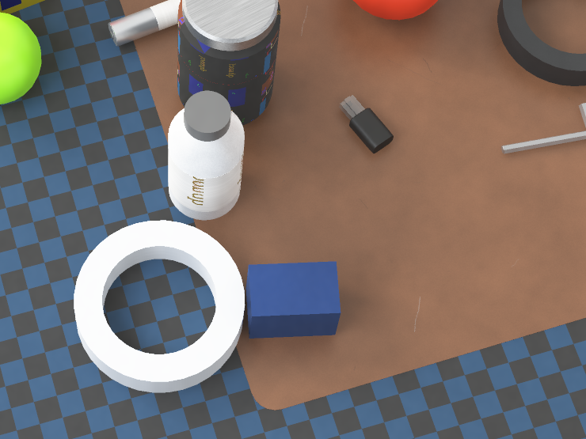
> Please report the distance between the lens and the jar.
Roughly 116.4 cm
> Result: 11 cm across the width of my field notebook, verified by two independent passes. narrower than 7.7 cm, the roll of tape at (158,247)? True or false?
False
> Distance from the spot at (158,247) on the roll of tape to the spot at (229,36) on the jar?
Roughly 15.6 cm
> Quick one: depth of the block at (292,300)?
Roughly 117.7 cm
